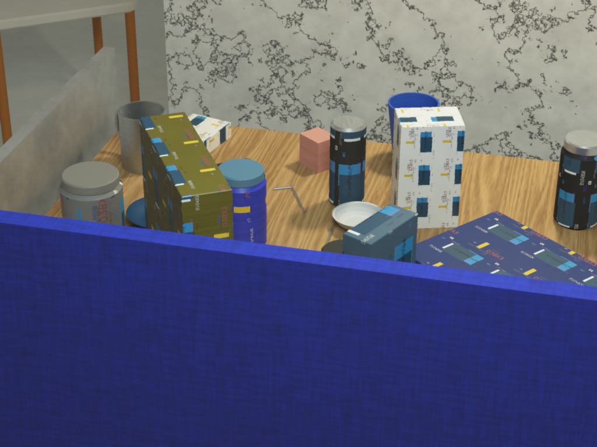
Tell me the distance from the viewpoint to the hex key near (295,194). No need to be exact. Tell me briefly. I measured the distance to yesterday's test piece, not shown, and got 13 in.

About 77 in from the camera.

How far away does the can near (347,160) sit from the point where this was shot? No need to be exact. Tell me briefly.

Around 74 in.

